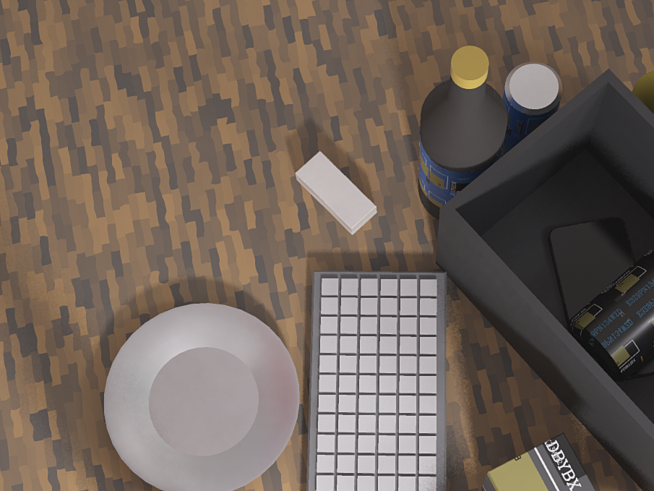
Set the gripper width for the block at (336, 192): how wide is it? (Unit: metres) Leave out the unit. 0.04
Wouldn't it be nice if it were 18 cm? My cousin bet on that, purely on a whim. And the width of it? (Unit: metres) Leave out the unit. 0.04
